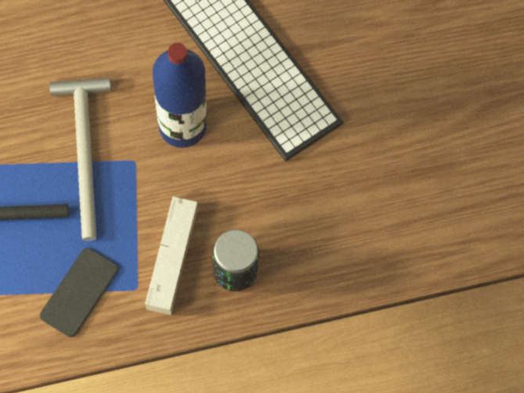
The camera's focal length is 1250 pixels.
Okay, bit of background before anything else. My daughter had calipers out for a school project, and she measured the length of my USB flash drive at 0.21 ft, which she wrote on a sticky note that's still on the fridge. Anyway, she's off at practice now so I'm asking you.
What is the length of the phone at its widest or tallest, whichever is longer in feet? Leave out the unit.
0.5
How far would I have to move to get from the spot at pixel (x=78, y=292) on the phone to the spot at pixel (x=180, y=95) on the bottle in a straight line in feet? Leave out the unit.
1.3
